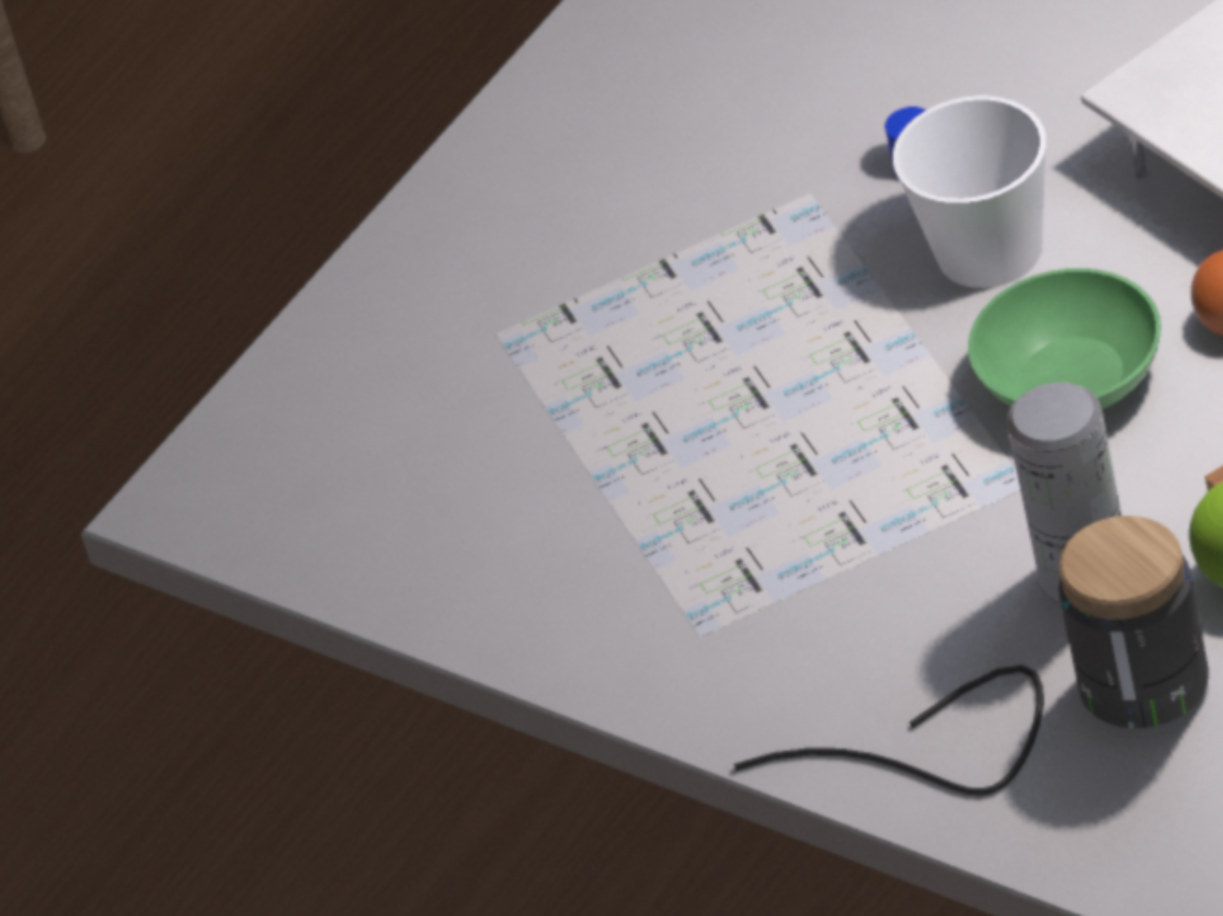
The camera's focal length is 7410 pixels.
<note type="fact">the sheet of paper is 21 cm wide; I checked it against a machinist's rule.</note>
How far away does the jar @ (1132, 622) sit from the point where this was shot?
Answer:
It's 401 cm away.
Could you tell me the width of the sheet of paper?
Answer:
Based on your figure, 21 cm.
